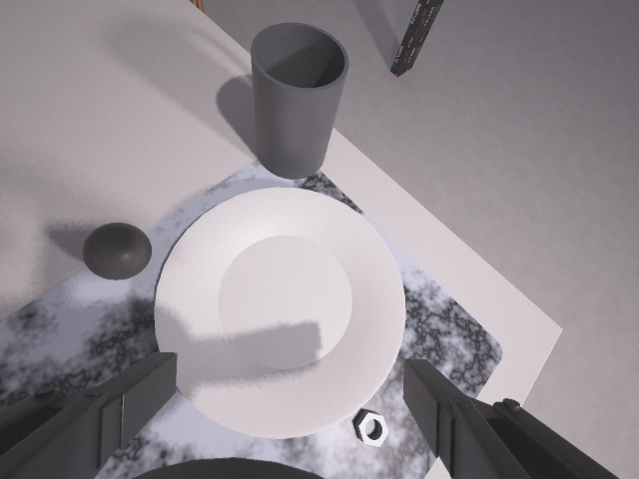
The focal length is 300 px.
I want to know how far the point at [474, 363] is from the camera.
About 0.249 m

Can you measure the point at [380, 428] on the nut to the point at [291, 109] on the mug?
About 0.239 m

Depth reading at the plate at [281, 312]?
About 0.237 m

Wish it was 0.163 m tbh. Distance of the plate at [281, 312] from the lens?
About 0.237 m

